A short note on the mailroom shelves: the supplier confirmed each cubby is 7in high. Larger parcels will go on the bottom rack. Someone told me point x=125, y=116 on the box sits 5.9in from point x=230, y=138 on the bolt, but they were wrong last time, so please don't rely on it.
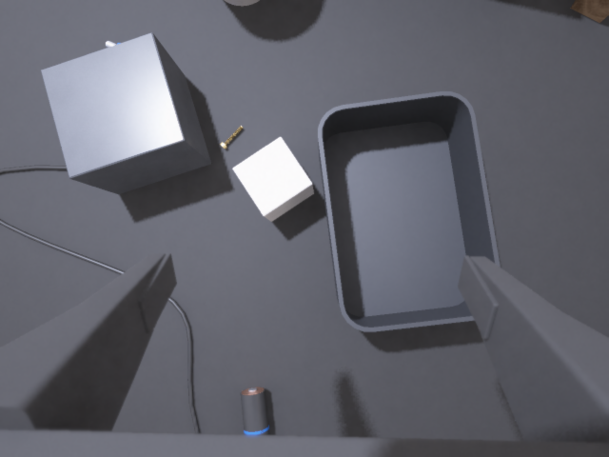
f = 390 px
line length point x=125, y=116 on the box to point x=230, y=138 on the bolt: 3.2in
